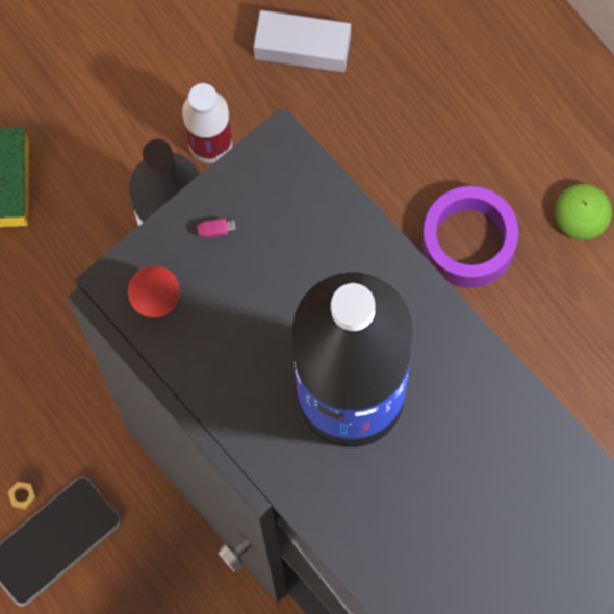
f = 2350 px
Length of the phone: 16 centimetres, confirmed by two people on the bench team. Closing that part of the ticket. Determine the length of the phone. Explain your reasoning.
Physical size = 16.0 cm (your figure)
No estimate is needed, so the answer is 16.0 cm.
